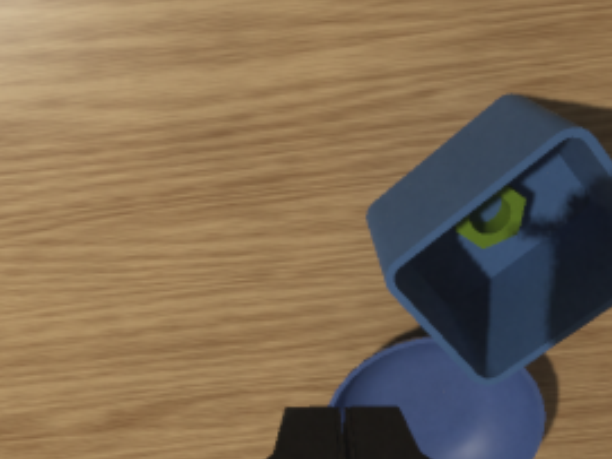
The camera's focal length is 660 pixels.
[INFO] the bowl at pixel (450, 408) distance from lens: 39.5 centimeters.
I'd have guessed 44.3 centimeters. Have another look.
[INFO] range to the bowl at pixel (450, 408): 39.5 centimeters.
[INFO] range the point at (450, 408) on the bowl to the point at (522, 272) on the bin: 10.1 centimeters.
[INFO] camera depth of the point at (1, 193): 34.6 centimeters.
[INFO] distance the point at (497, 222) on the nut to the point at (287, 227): 11 centimeters.
